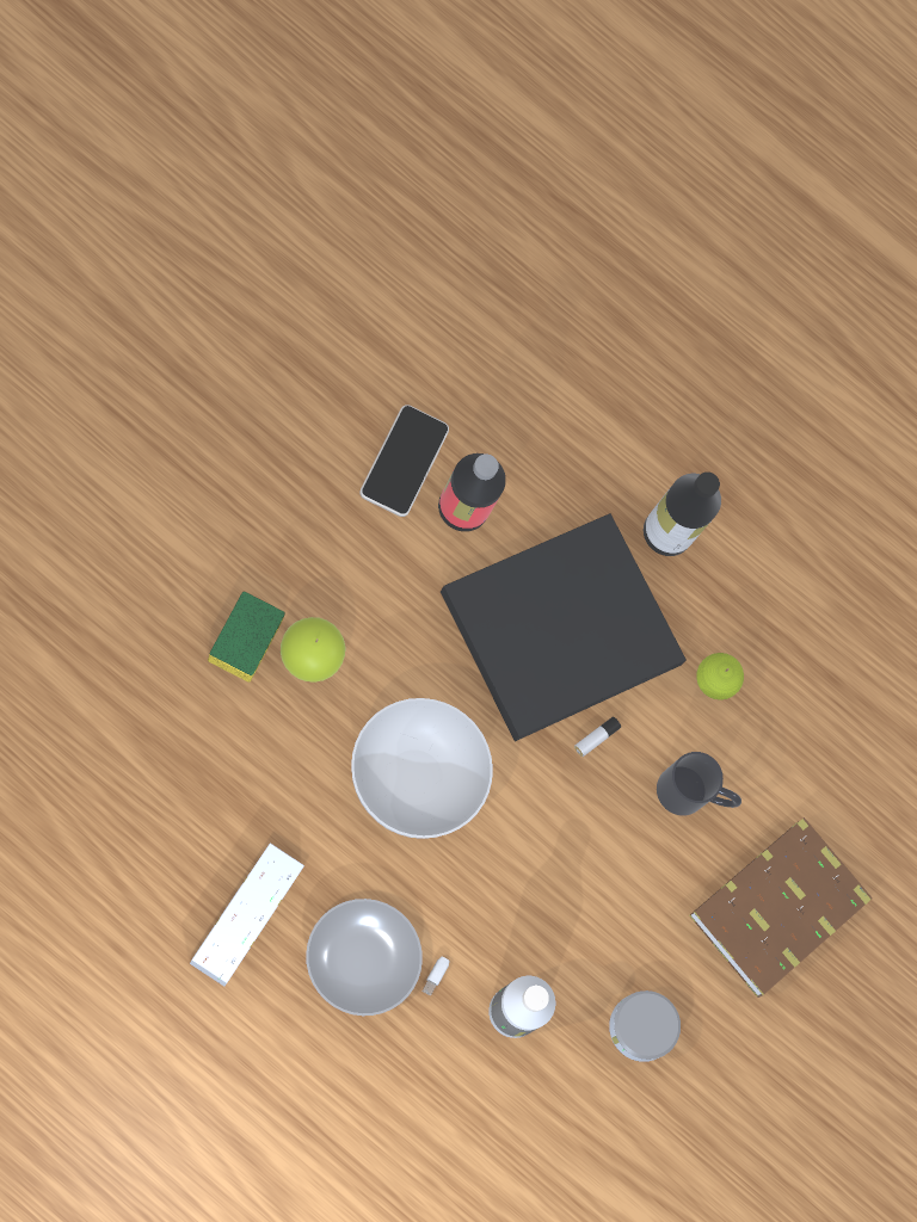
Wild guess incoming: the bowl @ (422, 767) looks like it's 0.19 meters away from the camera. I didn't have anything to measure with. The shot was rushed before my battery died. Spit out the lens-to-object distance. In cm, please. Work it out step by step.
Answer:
Actual span ≈ 17.8 cm
Edge pixels: (371, 718), (472, 818)
Apparent span = sqrt((472 - 371)^2 + (818 - 718)^2) = 142 px
Focal length ≈ 2490 px
Distance from the camera = focal length * actual span / apparent span = 2490 * 17.8 / 142 = 312.1 cm
